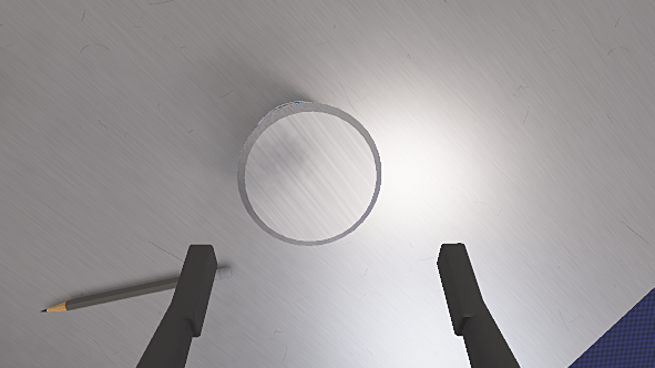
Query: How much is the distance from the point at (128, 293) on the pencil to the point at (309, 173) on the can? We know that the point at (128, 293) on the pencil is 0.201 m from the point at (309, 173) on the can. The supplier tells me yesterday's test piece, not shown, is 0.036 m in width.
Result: 0.201 m
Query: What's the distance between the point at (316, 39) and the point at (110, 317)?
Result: 0.269 m
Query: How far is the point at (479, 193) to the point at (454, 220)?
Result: 0.03 m
